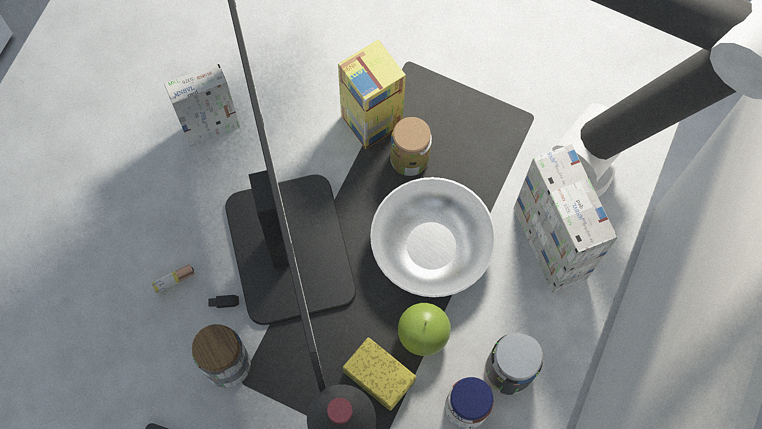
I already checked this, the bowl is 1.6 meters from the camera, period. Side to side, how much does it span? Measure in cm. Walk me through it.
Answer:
Distance = 160.0 cm (your figure)
Endpoints: (370, 237), (495, 237)
Size in the image = 495 - 370 = 125 px
Focal length: about 1070 px
Actual size = distance * size in the image / focal length = 160.0 * 125 / 1070 = 18.7 cm
